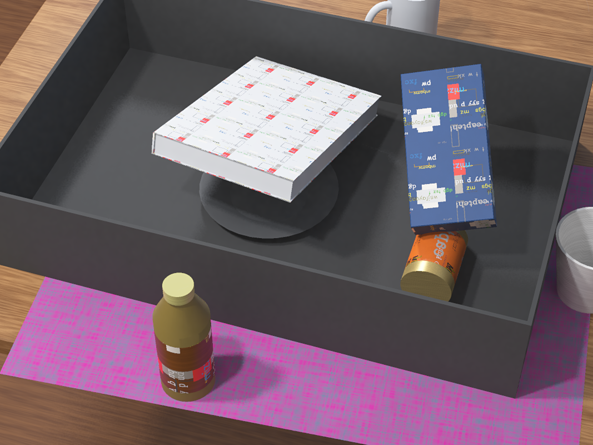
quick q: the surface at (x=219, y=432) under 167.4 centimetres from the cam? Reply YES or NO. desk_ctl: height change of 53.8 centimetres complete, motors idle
NO
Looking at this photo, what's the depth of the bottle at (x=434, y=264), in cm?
133.1
